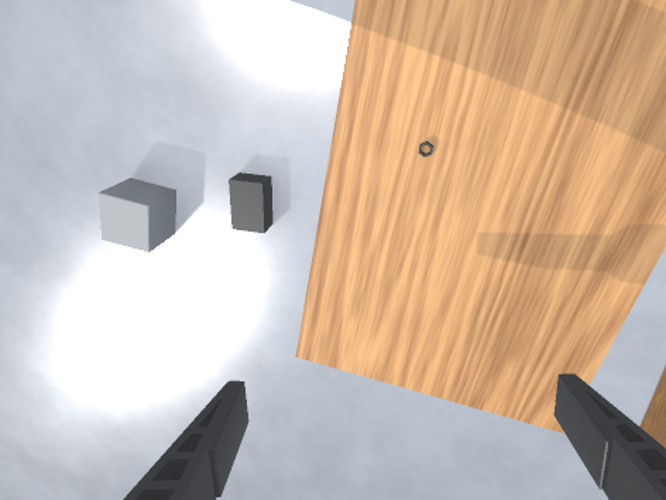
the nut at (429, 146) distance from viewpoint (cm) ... 34.6
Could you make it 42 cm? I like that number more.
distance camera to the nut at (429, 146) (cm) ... 34.6
